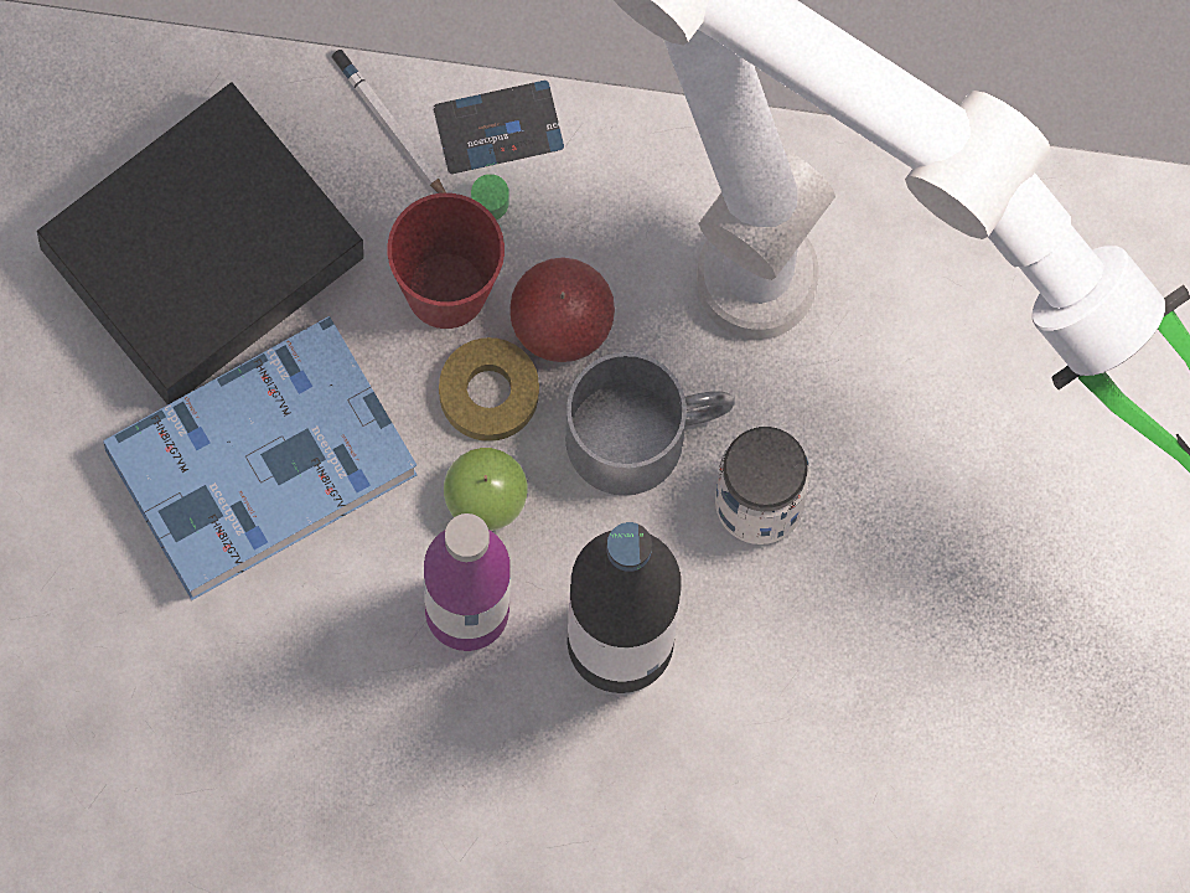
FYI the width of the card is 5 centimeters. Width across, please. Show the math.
Physical span ≈ 5.0 cm (as stated)
There's nothing to calculate: the width is 5.0 cm.
